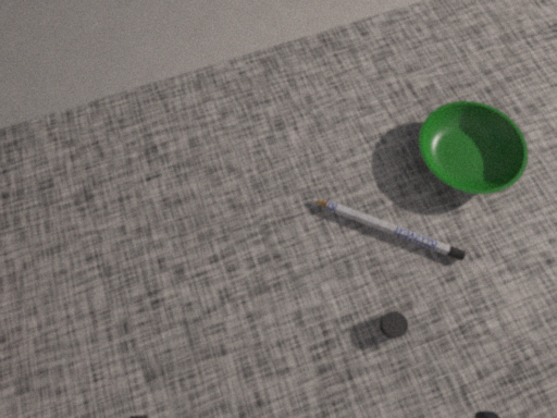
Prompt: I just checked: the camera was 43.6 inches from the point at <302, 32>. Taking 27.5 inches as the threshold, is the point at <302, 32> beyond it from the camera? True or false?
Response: true

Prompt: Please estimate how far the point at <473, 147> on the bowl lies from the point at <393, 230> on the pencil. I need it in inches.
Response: 3

